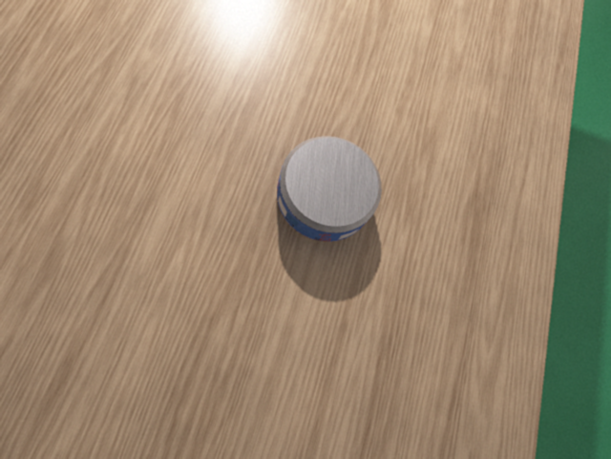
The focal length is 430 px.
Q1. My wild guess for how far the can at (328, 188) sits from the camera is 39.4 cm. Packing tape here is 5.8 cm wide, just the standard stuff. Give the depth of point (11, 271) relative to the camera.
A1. Roughly 31.9 cm.

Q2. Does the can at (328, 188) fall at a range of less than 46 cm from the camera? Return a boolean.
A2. True

